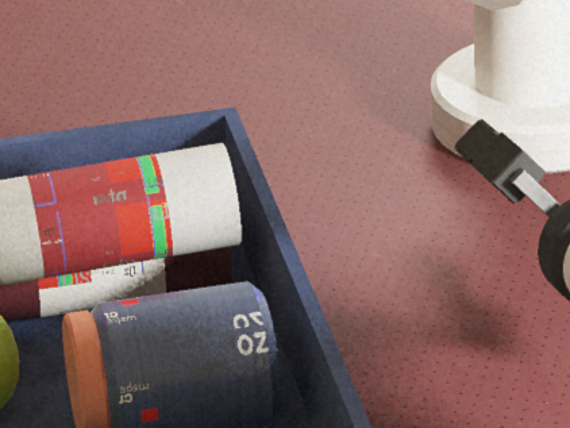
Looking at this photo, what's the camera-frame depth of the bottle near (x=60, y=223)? The range from the camera to the bottle near (x=60, y=223) is 1.62m.
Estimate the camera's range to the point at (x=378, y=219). The point at (x=378, y=219) sits 1.8m from the camera.
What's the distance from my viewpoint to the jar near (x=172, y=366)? The camera sees the jar near (x=172, y=366) at a depth of 1.55m.
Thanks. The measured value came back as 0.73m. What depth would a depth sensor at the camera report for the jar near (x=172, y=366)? The jar near (x=172, y=366) sits 0.73m from the camera.
